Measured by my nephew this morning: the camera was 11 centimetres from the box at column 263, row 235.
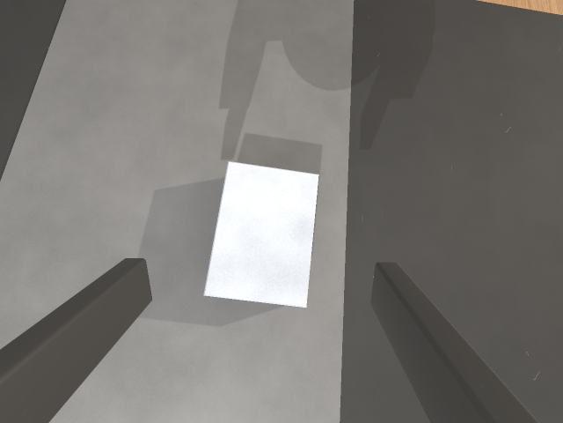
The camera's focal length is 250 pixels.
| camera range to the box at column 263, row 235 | 11 centimetres. |
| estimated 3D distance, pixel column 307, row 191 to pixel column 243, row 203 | 3 centimetres. |
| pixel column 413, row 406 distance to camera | 11.9 centimetres. |
